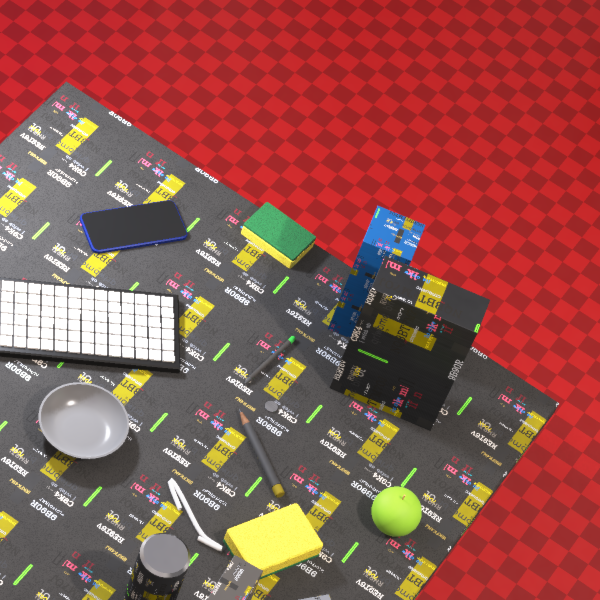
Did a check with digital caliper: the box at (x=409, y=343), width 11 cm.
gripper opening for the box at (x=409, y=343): 11 cm
